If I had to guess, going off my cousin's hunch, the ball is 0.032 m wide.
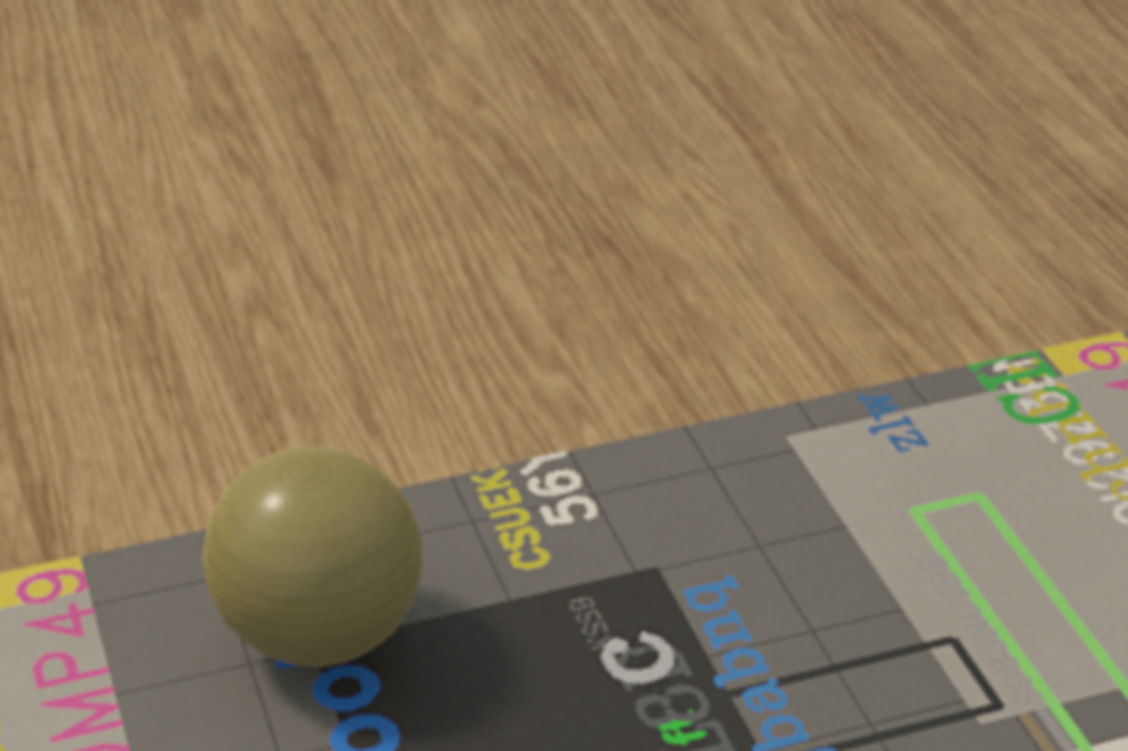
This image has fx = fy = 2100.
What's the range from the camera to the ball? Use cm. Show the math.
Real size ≈ 4.1 cm
Endpoints: (236, 479), (391, 633)
Size in pixels = √((391 - 236)² + (633 - 479)²) = 218 px
Distance from the camera = focal length × real size / size in pixels = 2100 × 4.1 / 218 = 39.5 cm
